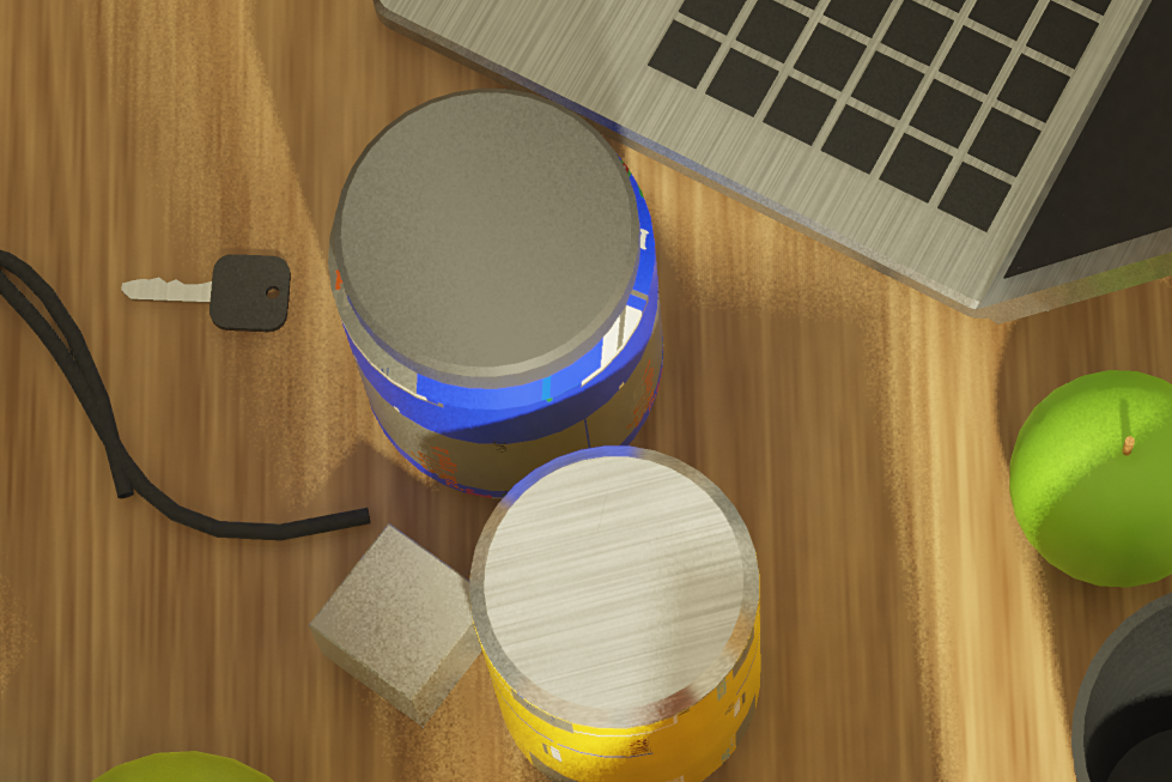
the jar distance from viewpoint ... 100.6cm.
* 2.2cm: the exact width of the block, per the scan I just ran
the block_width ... 2.2cm.
